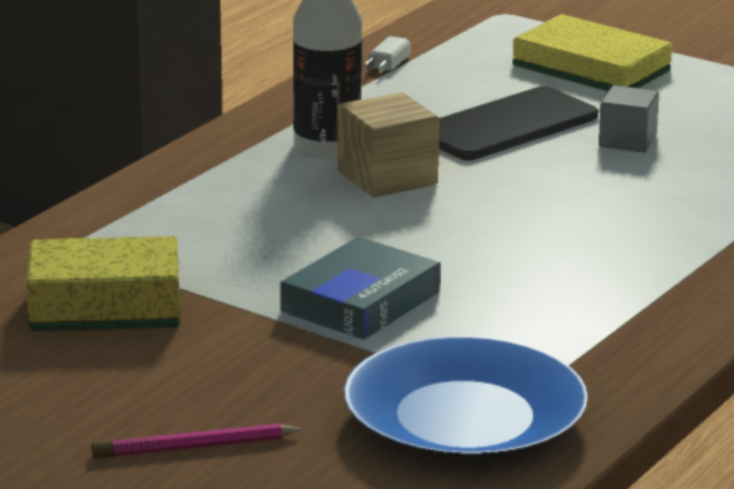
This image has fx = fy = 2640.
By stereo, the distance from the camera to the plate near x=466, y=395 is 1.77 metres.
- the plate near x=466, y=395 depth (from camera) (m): 1.77
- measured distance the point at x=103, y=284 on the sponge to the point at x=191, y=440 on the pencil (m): 0.18
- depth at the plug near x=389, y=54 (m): 2.3
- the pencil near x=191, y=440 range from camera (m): 1.71
